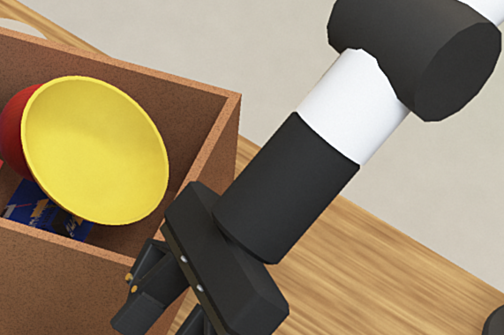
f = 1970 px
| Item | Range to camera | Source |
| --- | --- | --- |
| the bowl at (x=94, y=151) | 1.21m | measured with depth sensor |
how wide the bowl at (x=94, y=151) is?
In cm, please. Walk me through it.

Depth = 121.0 cm (given)
Endpoints: (39, 89), (148, 212)
Apparent size = sqrt((148 - 39)^2 + (212 - 89)^2) = 164 px
Real size = depth * apparent size / focal length = 121.0 * 164 / 1970 = 10.1 cm
